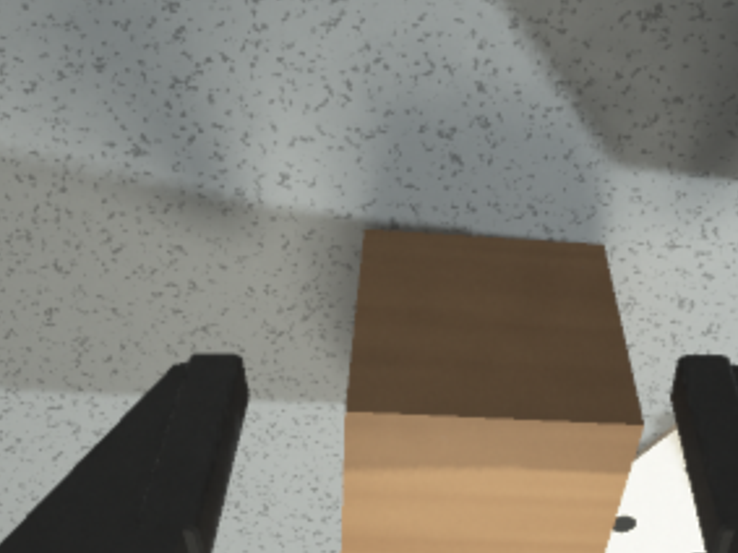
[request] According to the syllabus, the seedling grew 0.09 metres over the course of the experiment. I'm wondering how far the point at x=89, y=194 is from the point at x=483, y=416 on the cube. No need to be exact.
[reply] Approx. 0.07 metres.
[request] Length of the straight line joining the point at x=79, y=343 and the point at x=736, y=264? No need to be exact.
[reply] Approx. 0.11 metres.
